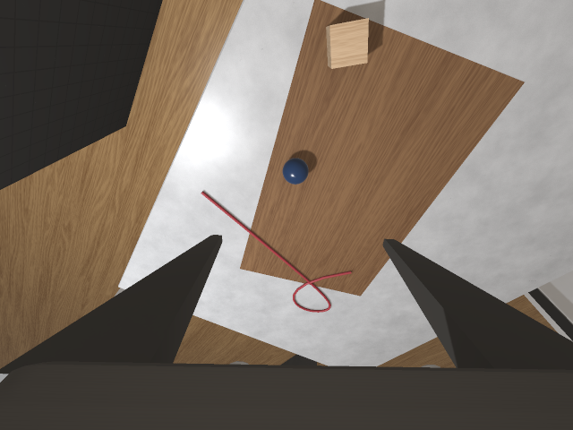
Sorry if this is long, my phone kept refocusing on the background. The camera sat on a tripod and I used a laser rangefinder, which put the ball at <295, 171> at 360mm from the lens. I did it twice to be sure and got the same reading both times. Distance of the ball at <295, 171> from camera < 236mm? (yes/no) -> no
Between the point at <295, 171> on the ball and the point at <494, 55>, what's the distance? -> ~282mm
